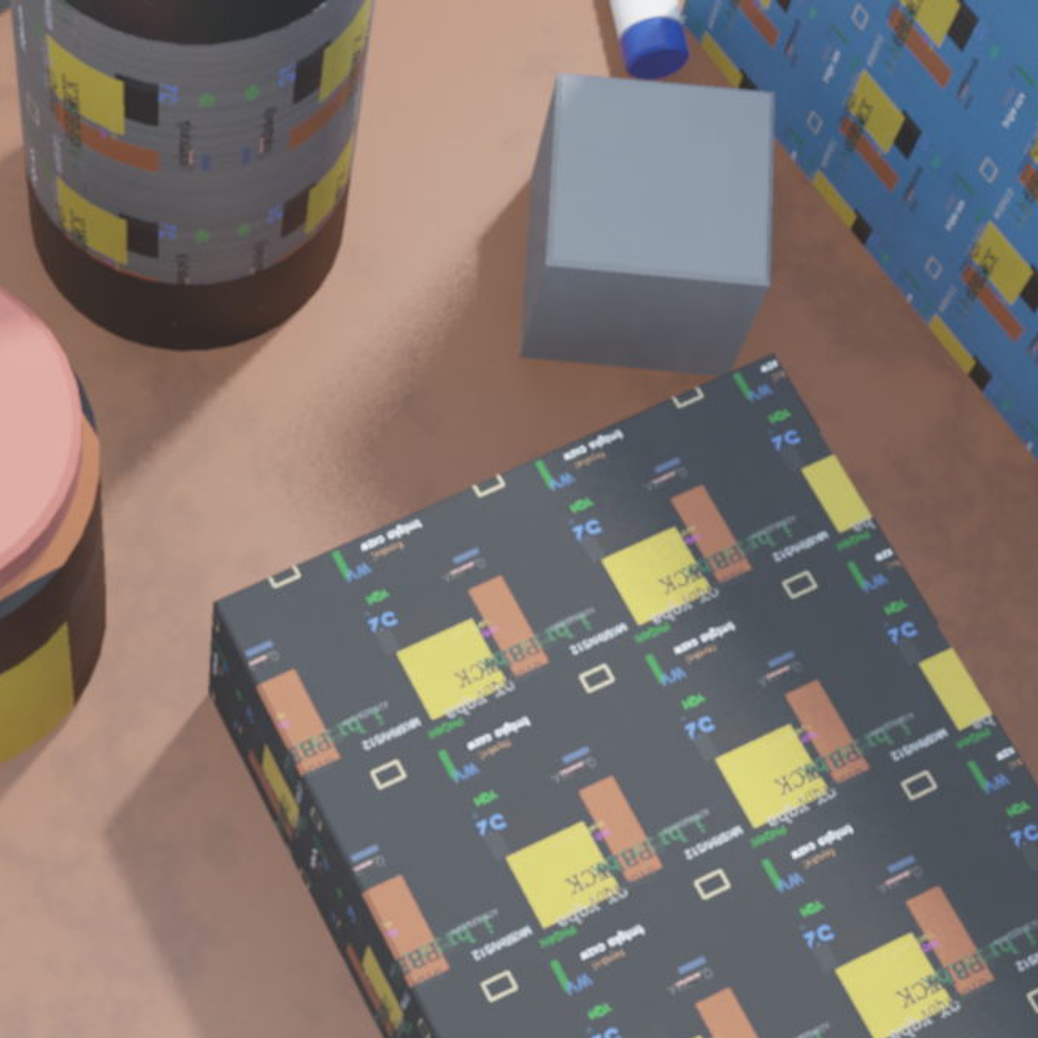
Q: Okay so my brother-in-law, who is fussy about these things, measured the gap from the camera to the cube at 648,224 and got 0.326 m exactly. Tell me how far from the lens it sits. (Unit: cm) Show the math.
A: Depth = 32.6 cm (as stated)
No estimate is needed, so the answer is 32.6 cm.
